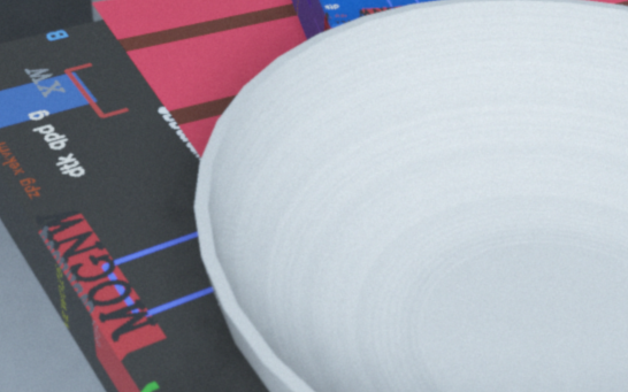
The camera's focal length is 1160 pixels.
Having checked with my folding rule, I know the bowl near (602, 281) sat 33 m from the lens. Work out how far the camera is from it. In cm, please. About 32.7 centimeters, going by the photo. Is 33 m a typo?
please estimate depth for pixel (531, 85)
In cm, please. 35.7 centimeters
